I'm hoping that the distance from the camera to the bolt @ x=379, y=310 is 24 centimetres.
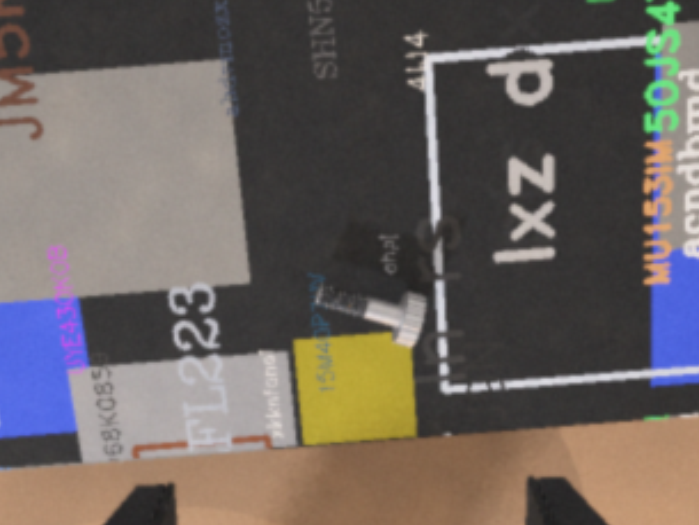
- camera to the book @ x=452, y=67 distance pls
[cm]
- 16.3 centimetres.
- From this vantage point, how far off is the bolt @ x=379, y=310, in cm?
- 17 centimetres.
